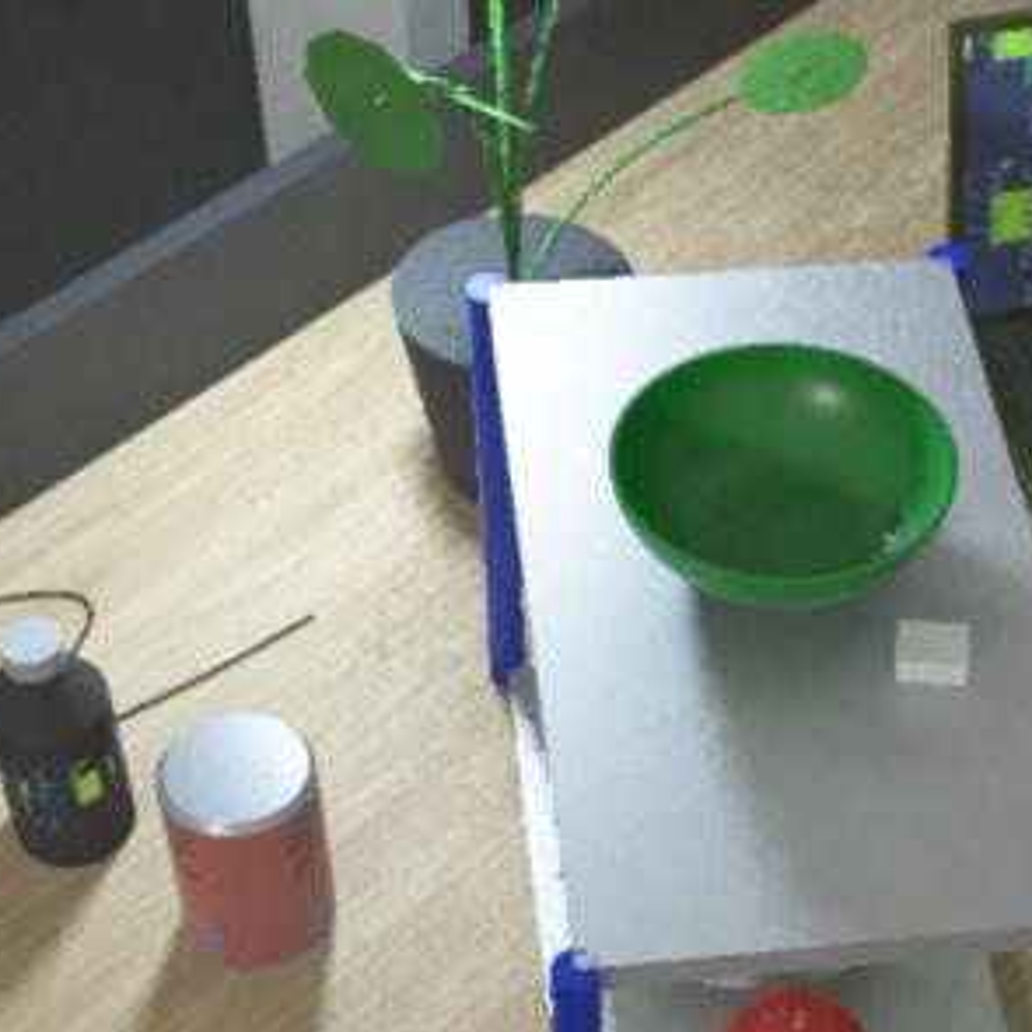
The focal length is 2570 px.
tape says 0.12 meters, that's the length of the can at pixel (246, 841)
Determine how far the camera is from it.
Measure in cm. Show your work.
Real size: about 12.0 cm (from the question)
Edge pixels: (224, 715), (274, 962)
Apparent size = sqrt((274 - 224)^2 + (962 - 715)^2) = 252 px
Distance = focal length * real size / apparent size = 2570 * 12.0 / 252 = 122.4 cm
